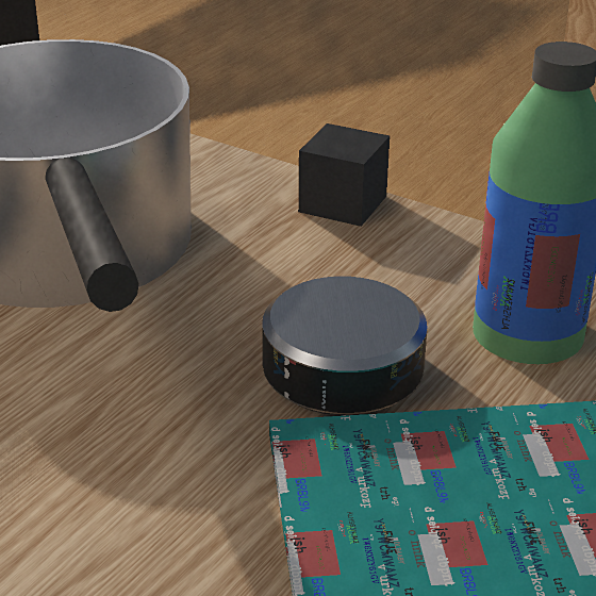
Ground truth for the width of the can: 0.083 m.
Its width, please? 0.083 m wide.
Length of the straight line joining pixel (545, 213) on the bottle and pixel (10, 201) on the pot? It comes to 0.285 m.
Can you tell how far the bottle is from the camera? The camera is 0.621 m from the bottle.
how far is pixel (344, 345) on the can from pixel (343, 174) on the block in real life It comes to 0.187 m.
